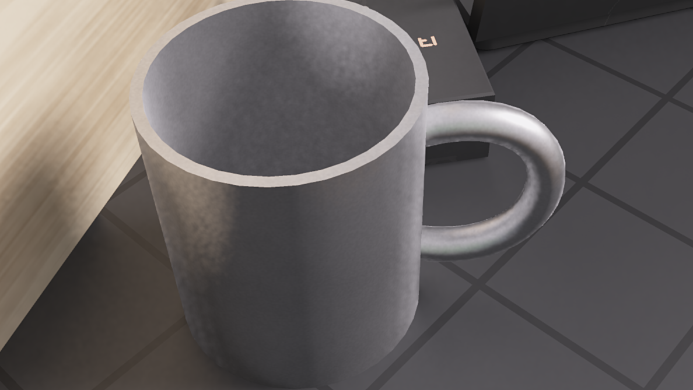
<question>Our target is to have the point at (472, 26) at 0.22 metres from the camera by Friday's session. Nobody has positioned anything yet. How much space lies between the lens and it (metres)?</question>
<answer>0.34</answer>
